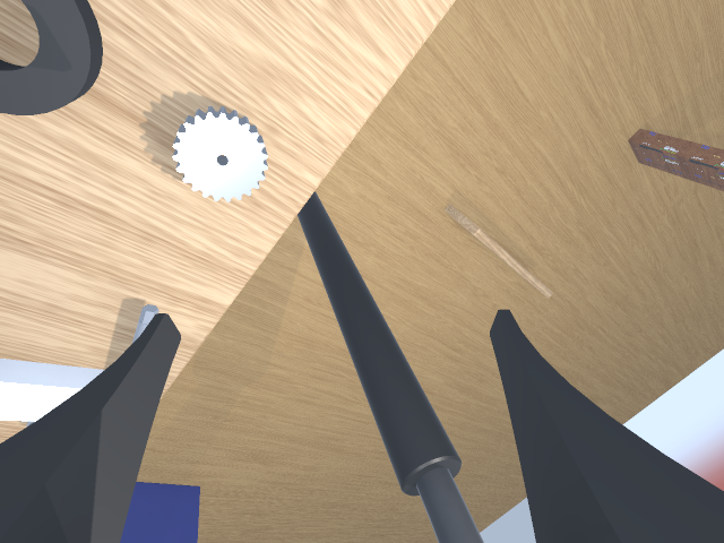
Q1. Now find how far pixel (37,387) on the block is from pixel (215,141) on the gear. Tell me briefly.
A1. 0.196 meters

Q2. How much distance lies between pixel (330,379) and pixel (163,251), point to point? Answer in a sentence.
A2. It comes to 1.675 meters.

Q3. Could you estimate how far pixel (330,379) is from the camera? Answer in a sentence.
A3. Its depth is about 1.802 meters.

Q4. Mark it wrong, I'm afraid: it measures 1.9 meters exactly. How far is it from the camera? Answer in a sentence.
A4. That's 1.9 meters.

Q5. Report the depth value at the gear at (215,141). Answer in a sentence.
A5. The camera is 0.191 meters from the gear at (215,141).

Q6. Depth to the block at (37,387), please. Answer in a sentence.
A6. That's 0.238 meters.

